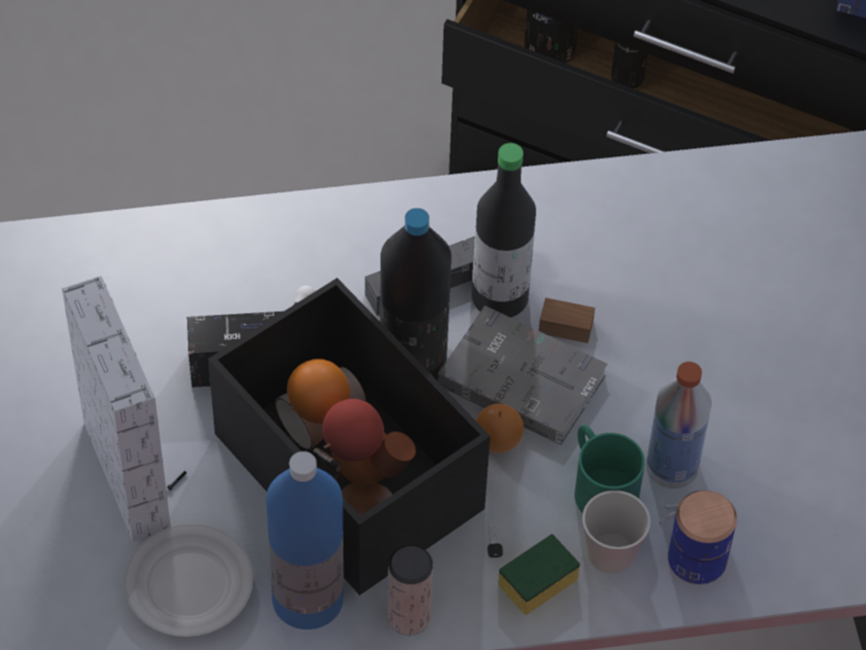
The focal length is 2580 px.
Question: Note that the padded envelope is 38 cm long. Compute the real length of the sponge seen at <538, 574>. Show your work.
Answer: Distance: about 314.8 cm
Endpoints: (507, 595), (570, 552)
Size in the image = sqrt((570 - 507)^2 + (595 - 552)^2) = 76 px
Real size = distance * size in the image / focal length = 314.8 * 76 / 2580 = 9.3 cm
